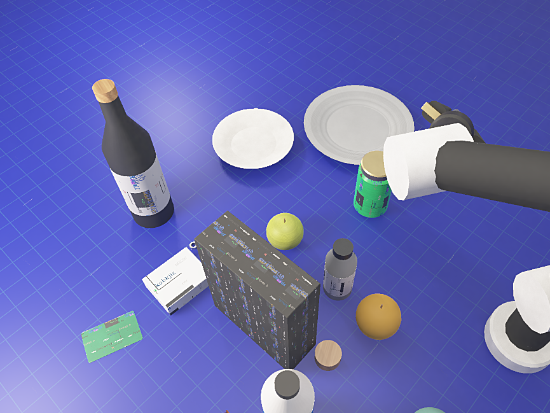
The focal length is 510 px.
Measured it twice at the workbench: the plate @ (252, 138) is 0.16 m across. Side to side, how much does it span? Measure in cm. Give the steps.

Real size = 16.0 cm (given)
Answer: 16.0 cm
